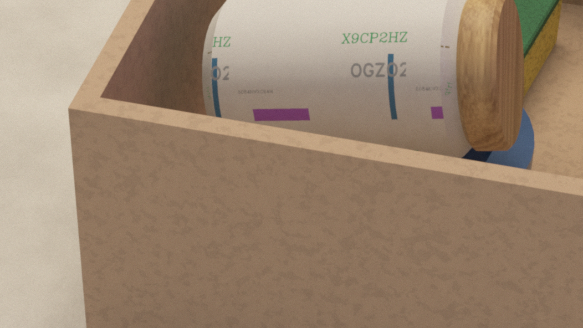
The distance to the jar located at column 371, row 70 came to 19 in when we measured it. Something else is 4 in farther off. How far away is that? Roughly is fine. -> 23 in.
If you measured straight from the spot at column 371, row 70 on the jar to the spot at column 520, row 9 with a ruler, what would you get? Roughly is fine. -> 6 in.
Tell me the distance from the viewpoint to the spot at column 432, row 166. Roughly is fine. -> 17 in.
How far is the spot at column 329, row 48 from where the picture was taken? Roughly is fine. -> 19 in.
